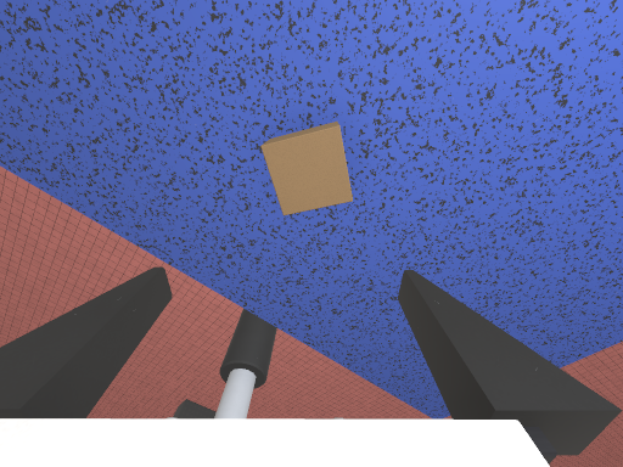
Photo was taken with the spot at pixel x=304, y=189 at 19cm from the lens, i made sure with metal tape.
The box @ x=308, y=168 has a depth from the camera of 18cm.
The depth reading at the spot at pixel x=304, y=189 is 19cm.
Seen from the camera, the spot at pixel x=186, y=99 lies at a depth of 20cm.
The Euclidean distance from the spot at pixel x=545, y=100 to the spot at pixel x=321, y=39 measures 18cm.
